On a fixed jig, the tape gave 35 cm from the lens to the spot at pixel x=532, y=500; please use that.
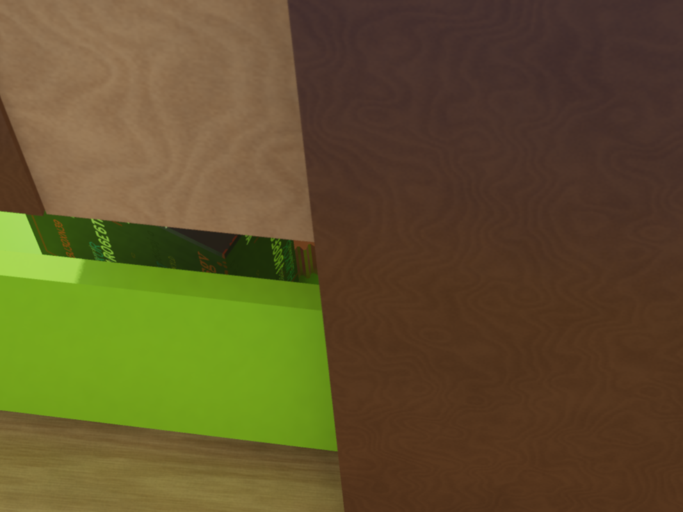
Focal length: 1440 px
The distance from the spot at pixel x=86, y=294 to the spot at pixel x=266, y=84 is 9.7 cm.
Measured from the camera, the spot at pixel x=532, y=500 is 35 cm away.
